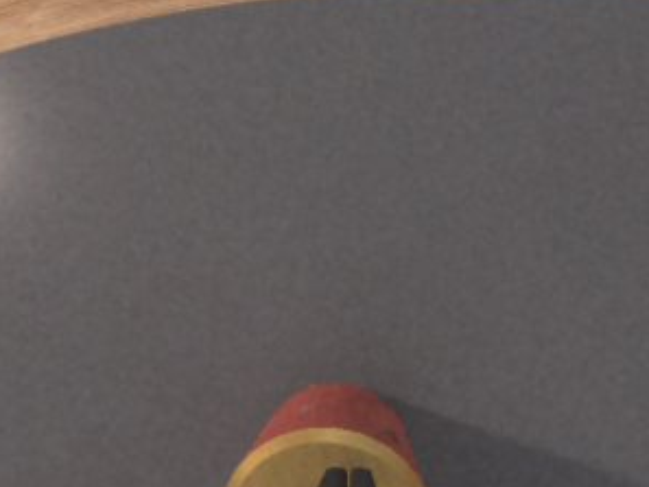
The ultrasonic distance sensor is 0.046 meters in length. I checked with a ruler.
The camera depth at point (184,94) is 0.306 meters.
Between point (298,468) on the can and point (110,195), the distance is 0.196 meters.
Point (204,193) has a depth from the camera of 0.3 meters.
